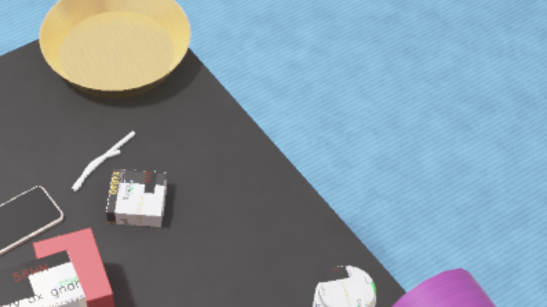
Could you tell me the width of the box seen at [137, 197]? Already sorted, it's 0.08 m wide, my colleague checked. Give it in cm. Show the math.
Real size = 8.0 cm (your figure)
Answer: 8.0 cm
